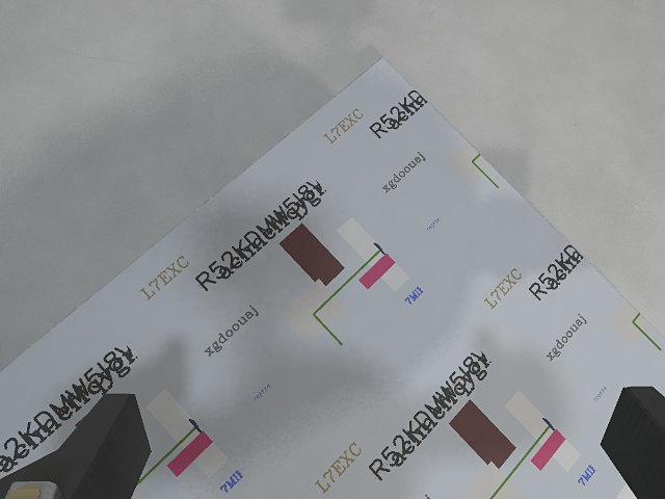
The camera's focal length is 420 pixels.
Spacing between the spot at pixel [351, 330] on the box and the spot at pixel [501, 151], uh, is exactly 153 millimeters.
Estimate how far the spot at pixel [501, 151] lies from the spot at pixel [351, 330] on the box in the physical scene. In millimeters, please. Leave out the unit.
153
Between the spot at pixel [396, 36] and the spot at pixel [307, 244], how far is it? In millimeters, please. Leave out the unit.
161
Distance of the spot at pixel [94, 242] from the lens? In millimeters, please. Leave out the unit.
209
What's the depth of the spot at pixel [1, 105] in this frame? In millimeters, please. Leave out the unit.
218
